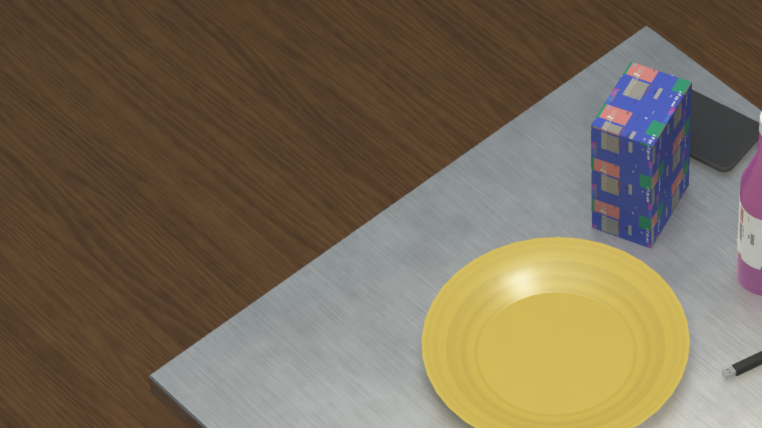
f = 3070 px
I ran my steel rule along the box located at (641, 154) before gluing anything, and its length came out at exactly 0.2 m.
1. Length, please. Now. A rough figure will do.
0.2 m end to end.
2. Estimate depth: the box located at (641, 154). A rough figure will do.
It's 3.2 m away.
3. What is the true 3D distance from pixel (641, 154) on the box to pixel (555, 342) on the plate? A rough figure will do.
I get 0.2 m.
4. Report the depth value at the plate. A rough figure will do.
It's 3.3 m away.
